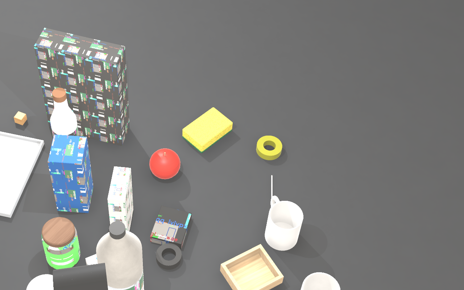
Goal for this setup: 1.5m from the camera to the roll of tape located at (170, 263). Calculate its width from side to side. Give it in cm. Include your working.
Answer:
Distance from the camera ≈ 172.9 cm
Edges: (156, 256), (181, 256)
Apparent size = 181 - 156 = 25 px
Focal length ≈ 770 px
Real size = distance from the camera * apparent size / focal length = 172.9 * 25 / 770 = 5.6 cm
